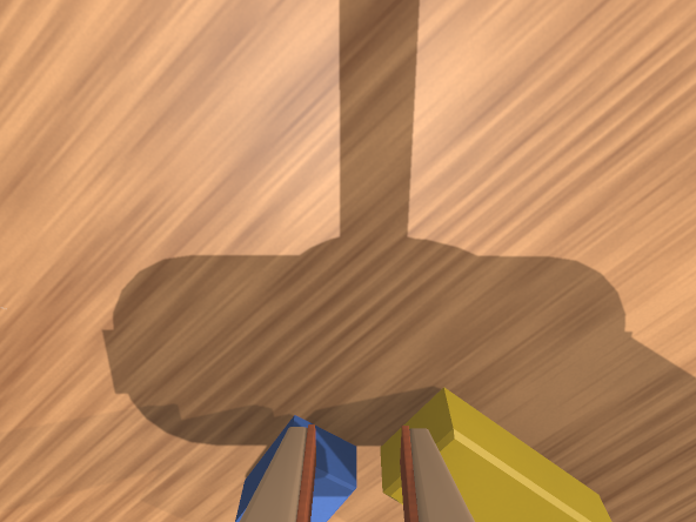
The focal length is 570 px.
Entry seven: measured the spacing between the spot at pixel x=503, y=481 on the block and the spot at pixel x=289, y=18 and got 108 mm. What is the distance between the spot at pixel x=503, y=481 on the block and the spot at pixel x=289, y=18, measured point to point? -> 108 mm
